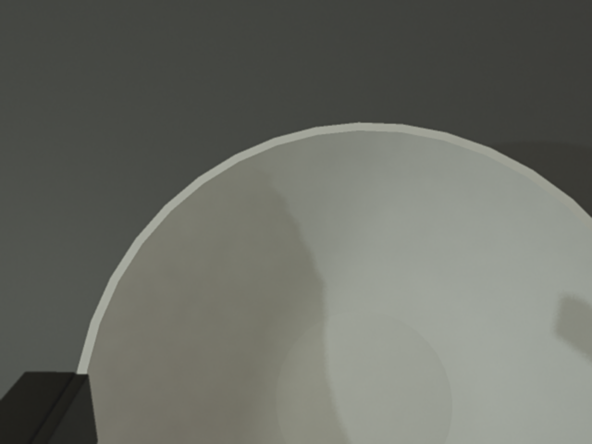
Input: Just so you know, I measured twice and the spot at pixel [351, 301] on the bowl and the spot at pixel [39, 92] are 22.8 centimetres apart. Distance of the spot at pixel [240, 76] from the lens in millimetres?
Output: It's 305 mm away.
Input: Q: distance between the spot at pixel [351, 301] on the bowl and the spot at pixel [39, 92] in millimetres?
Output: The stated value is 228 mm.
